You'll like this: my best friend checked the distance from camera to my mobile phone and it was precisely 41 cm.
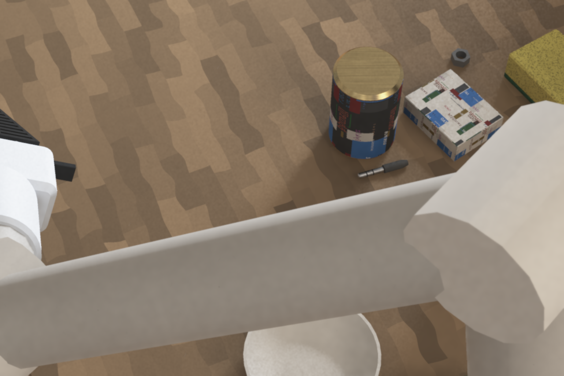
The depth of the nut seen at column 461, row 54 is 138 cm.
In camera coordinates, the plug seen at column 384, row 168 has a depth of 128 cm.
